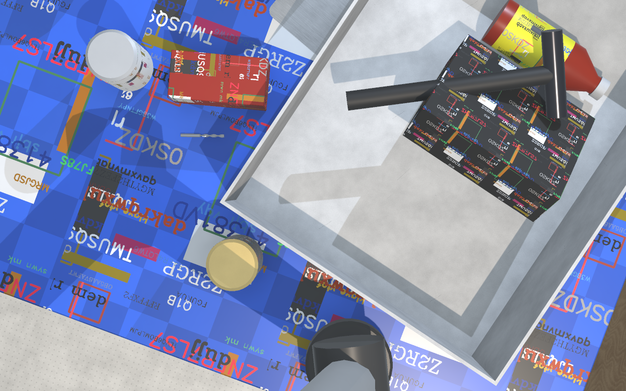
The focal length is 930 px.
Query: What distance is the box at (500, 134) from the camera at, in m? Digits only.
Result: 1.163
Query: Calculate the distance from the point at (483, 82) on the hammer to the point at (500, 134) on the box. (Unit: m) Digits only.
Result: 0.069
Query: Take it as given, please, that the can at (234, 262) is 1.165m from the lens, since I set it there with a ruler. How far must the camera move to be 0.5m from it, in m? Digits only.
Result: 0.665
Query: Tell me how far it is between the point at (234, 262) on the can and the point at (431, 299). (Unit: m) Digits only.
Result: 0.295
